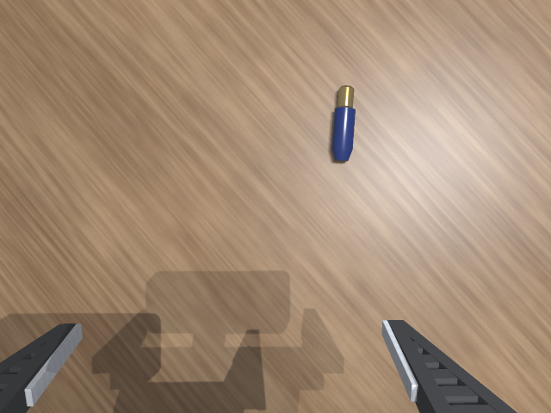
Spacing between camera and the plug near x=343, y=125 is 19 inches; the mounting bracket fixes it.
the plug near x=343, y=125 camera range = 19 inches
